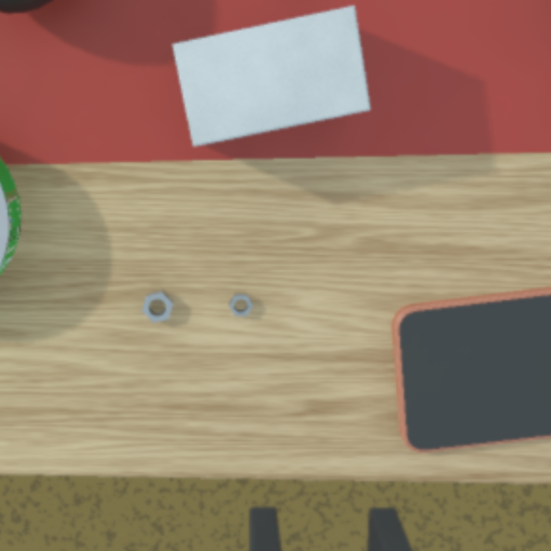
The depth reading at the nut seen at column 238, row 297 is 38.9 centimeters.
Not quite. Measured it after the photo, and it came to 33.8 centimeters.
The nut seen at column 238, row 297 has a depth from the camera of 33.8 centimeters.
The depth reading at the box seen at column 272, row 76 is 28.5 centimeters.
